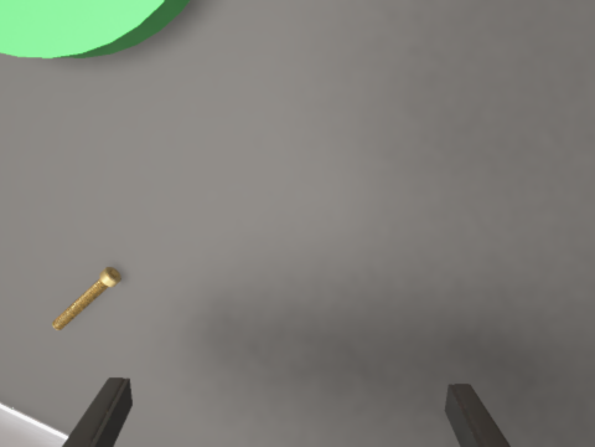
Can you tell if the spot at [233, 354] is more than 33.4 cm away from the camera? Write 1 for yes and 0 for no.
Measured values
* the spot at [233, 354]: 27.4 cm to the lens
0
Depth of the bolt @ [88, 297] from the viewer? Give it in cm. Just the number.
25.3
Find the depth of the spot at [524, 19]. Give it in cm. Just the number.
21.6
